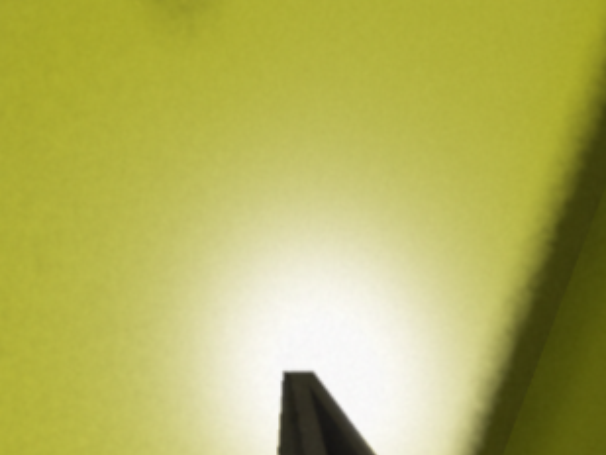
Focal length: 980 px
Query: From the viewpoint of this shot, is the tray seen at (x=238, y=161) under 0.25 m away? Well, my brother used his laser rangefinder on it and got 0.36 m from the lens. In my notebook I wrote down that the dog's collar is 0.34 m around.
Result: no
